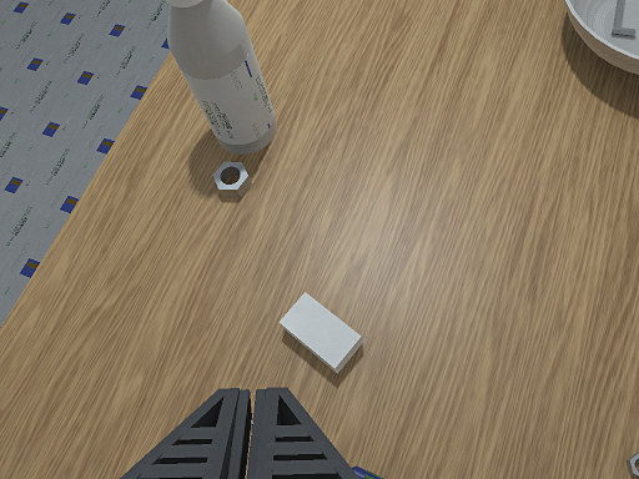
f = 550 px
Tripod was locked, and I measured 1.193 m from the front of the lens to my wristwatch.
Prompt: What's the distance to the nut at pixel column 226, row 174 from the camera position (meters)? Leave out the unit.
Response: 0.451

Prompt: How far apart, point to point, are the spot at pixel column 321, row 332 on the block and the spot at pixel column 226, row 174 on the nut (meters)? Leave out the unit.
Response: 0.16

